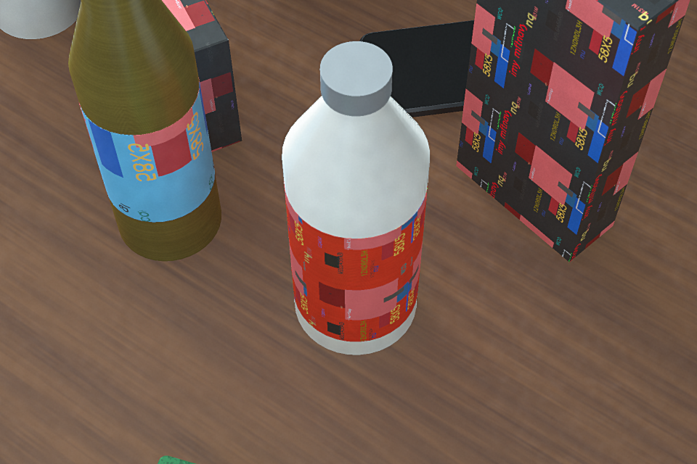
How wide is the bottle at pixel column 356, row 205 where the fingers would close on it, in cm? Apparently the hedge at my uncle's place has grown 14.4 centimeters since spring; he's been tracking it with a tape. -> Approximately 6.5 centimetres.
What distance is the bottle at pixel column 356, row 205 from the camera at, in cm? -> Approximately 50 centimetres.
